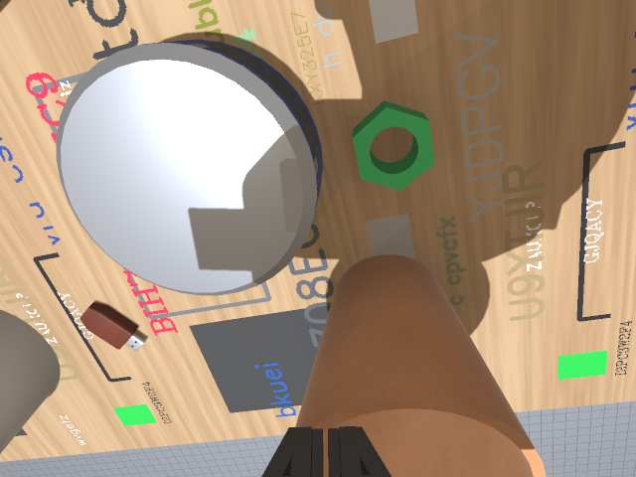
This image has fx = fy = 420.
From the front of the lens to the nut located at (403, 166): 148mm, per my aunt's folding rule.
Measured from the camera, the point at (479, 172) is 156mm away.
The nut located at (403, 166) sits 148mm from the camera.
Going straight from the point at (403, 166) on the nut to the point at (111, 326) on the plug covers 152mm.
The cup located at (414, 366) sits 106mm from the camera.
